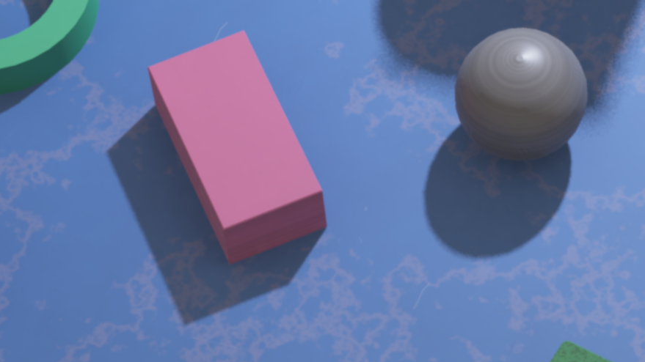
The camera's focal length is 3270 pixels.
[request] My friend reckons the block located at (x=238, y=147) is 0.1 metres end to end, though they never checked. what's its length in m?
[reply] Around 0.11 metres, longest side.
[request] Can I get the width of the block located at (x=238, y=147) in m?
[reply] I'd say 0.06 metres.
